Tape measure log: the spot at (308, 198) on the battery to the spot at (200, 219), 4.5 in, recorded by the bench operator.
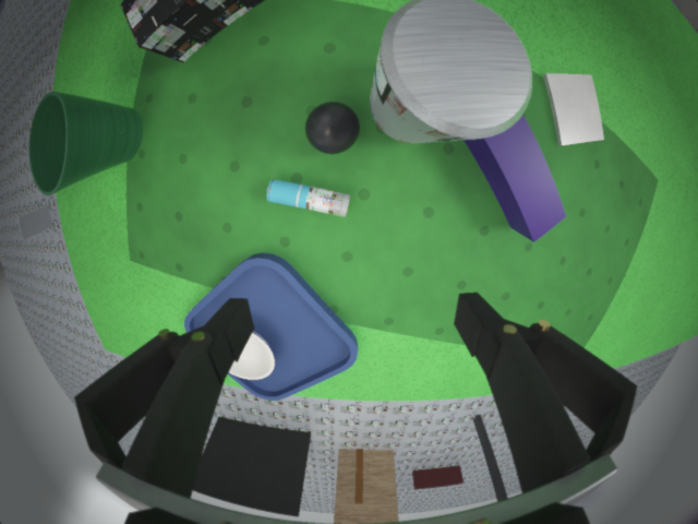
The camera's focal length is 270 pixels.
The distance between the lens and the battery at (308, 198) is 7.9 in.
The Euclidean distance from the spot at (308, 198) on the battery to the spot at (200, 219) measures 4.5 in.
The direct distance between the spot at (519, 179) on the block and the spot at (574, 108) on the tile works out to 4.8 in.
